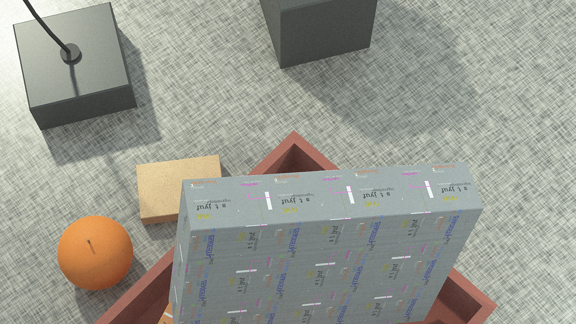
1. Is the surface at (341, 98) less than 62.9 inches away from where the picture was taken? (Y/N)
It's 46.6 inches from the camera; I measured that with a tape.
Y
